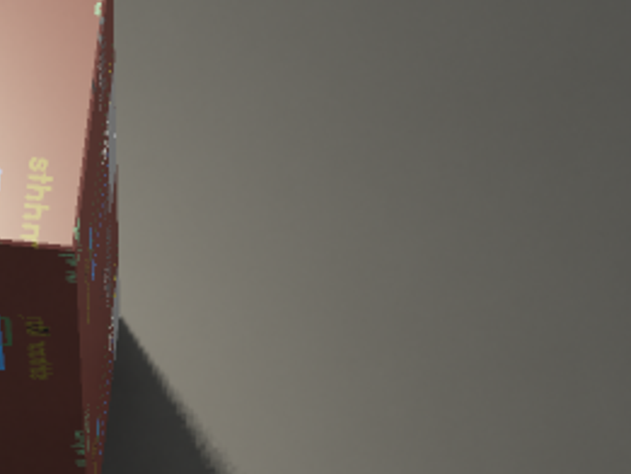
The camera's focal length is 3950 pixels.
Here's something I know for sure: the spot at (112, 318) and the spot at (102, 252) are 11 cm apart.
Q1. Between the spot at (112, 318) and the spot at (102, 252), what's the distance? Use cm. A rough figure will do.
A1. 11 cm.

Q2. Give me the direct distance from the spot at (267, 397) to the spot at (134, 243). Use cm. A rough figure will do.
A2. Approx. 8 cm.

